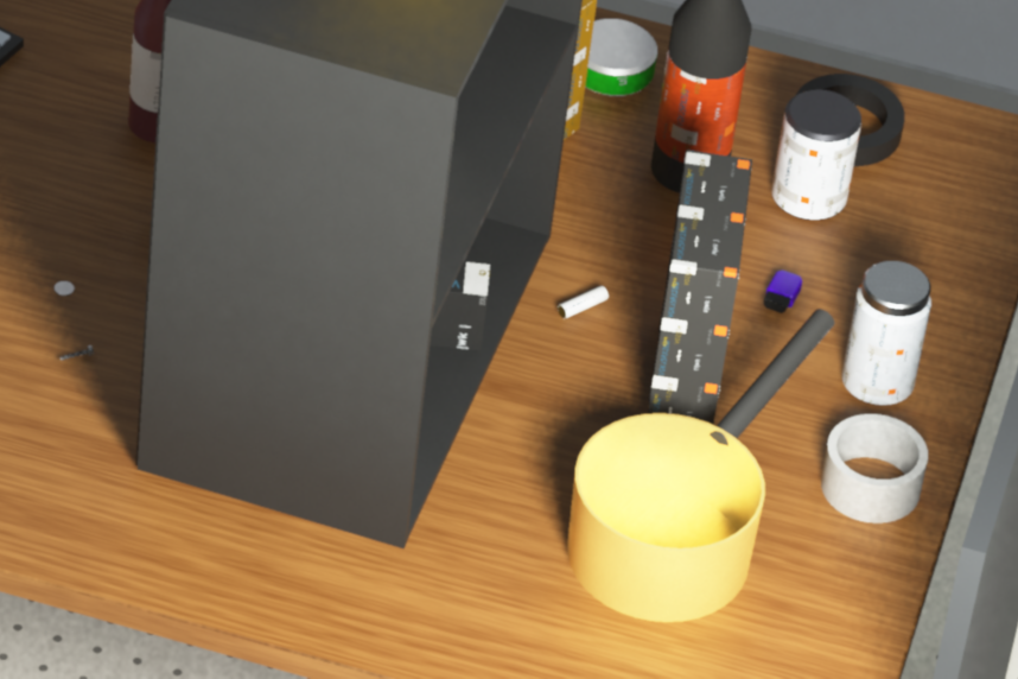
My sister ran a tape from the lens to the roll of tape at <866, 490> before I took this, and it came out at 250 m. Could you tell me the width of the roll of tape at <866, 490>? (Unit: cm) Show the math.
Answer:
250 m can't be right, so I'll go by the picture.
Depth ≈ 472.2 cm
Opposite edges: (824, 458), (922, 478)
Apparent span = sqrt((922 - 824)^2 + (478 - 458)^2) = 100 px
Focal length ≈ 5190 px
Physical span = depth * apparent span / focal length = 472.2 * 100 / 5190 = 9.1 cm
